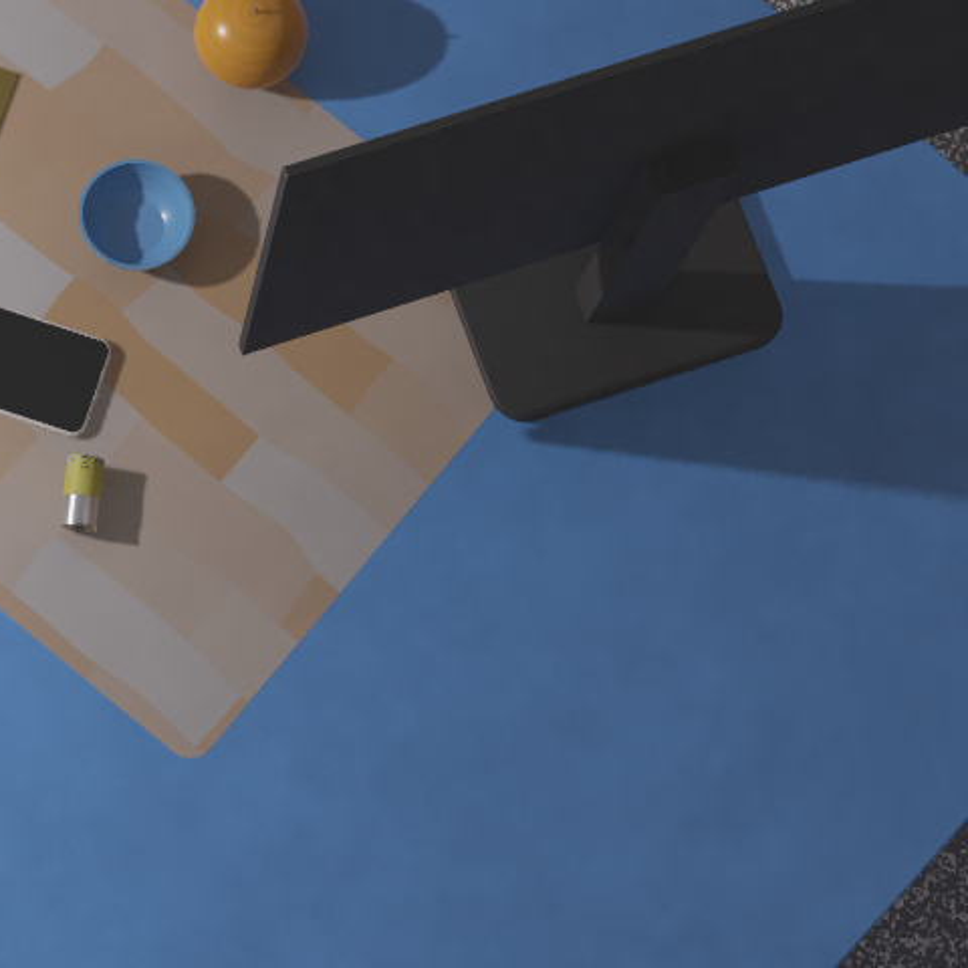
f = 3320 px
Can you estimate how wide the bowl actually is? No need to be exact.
8 cm.
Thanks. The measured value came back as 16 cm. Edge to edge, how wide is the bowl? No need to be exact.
16 cm.
